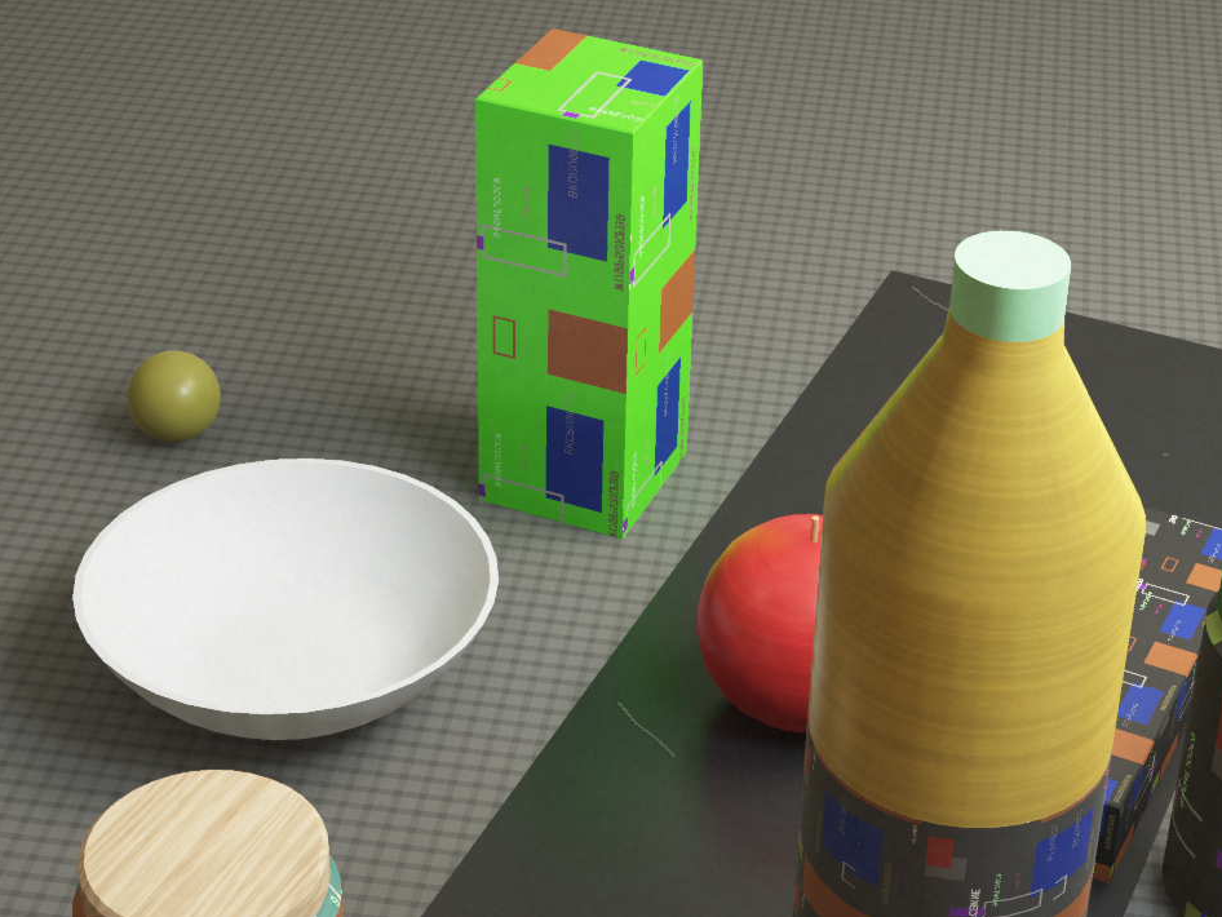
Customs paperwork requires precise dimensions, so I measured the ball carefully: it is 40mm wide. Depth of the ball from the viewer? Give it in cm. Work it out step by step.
Actual size ~ 4.0 cm, as given
Opposite edges: (130, 413), (215, 379)
Size in pixels = sqrt((215 - 130)**2 + (413 - 379)**2) = 92 px
Focal length ~ 2660 px
Distance from the camera = focal length * actual size / size in pixels = 2660 * 4.0 / 92 = 115.7 cm
